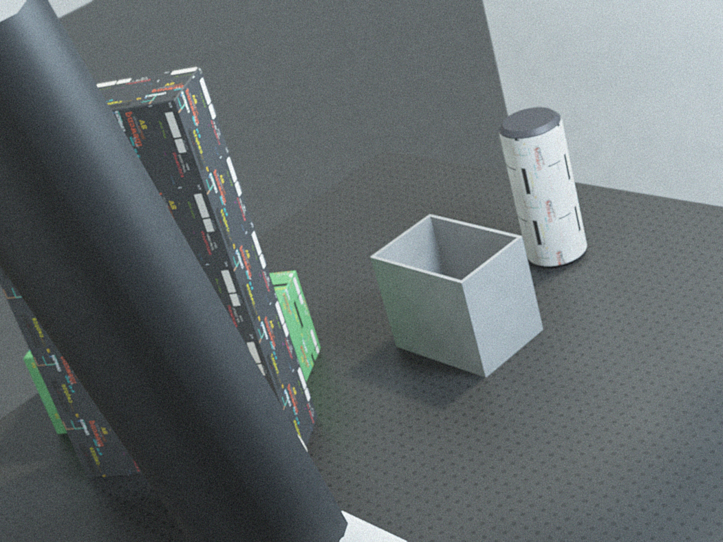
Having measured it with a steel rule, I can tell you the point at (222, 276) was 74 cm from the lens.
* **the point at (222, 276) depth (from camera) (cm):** 74
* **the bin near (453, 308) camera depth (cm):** 81.4
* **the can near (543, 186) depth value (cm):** 88.4
